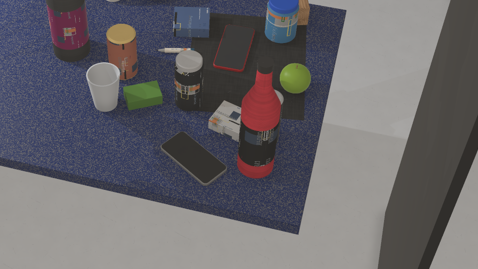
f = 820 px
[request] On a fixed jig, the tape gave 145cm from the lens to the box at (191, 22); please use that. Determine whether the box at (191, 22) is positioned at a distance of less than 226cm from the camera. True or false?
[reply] True
